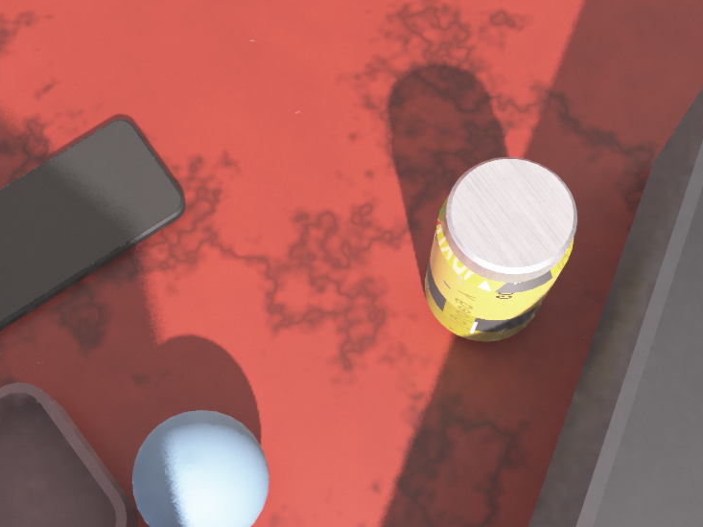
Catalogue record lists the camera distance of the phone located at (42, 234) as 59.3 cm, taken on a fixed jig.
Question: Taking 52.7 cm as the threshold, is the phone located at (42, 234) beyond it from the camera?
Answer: Yes.

